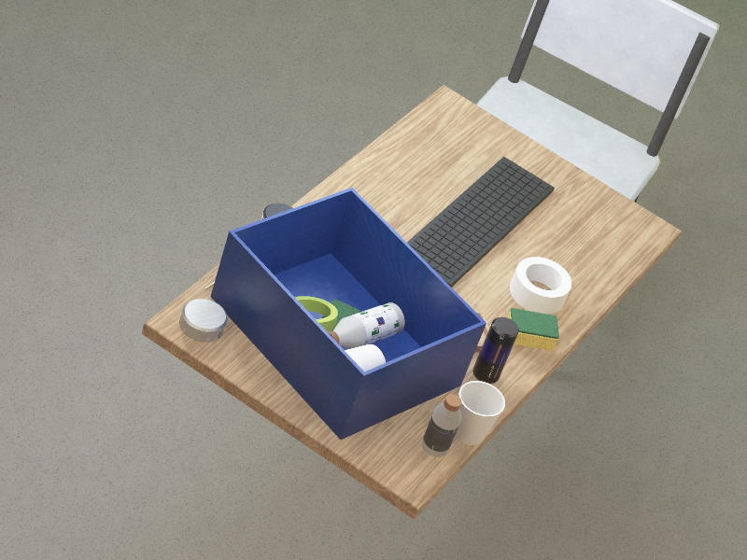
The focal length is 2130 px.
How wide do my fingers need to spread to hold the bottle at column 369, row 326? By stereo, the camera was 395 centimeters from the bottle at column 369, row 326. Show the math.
Depth = 395.0 cm, as given
Endpoints: (361, 311), (371, 342)
Apparent size = sqrt((371 - 361)^2 + (342 - 311)^2) = 33 px
Real size = depth * apparent size / focal length = 395.0 * 33 / 2130 = 6.1 cm
